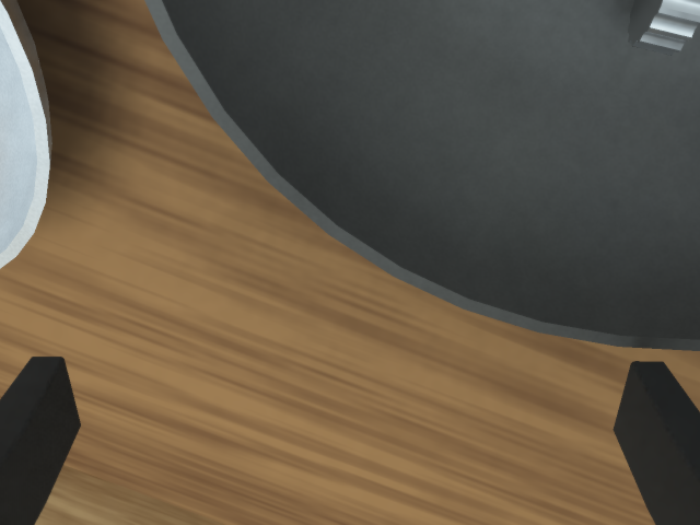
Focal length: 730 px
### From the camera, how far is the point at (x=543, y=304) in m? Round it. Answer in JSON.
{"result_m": 0.15}

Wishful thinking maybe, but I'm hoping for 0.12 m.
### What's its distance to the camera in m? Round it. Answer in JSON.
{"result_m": 0.15}

